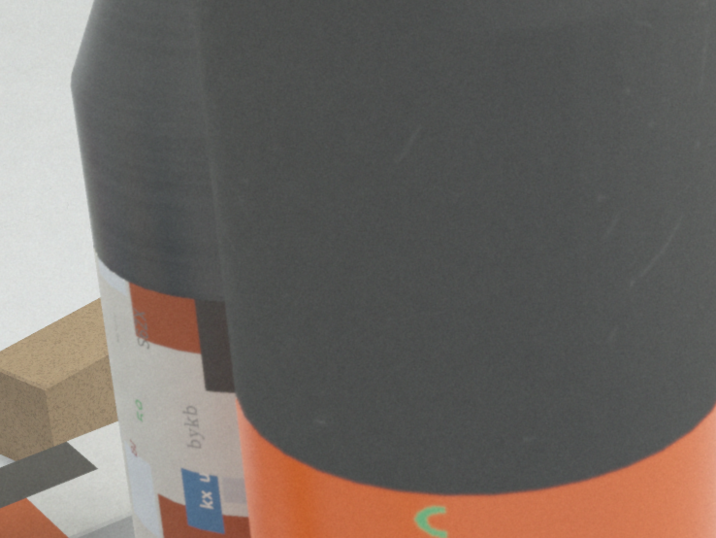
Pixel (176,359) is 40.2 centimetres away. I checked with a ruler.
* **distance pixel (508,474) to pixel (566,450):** 1 centimetre.
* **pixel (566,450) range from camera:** 31.2 centimetres.
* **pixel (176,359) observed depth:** 40.2 centimetres.
